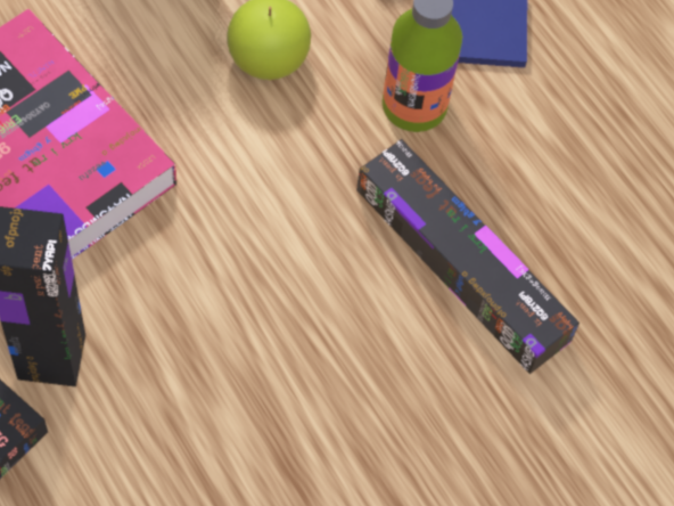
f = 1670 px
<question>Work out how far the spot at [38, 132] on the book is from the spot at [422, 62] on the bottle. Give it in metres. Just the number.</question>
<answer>0.31</answer>
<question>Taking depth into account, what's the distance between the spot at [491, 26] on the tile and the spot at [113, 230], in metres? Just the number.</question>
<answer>0.37</answer>
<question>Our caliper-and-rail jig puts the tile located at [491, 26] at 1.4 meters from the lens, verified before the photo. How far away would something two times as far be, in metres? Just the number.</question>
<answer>2.8</answer>
